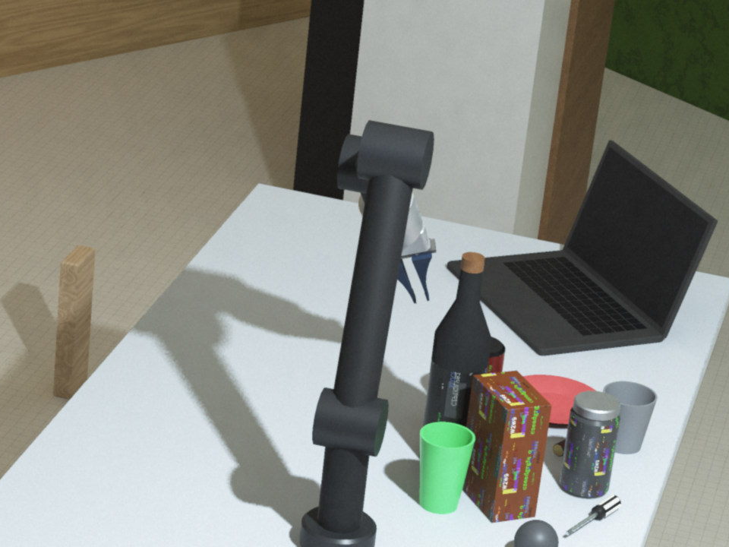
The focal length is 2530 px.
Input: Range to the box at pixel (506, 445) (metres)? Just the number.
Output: 3.23
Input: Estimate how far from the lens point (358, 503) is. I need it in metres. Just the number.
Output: 3.14
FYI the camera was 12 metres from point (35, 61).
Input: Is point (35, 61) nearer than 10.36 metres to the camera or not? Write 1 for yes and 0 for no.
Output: 0
